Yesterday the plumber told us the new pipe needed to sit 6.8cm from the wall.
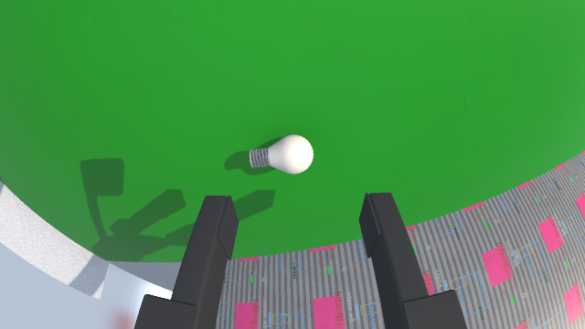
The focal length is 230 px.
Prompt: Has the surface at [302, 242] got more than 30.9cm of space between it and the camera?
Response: nope

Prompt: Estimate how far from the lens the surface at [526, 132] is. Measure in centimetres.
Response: The camera is separated from the surface at [526, 132] by 14cm.

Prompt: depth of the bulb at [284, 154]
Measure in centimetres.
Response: The bulb at [284, 154] is at a depth of 12.9cm.

